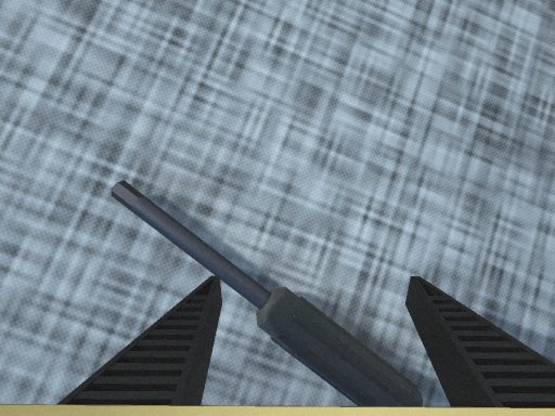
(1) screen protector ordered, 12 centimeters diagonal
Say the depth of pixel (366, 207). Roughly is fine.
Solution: About 15 centimeters.
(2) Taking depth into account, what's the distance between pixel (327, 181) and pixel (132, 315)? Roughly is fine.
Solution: About 10 centimeters.
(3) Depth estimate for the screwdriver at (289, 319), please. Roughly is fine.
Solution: About 12 centimeters.
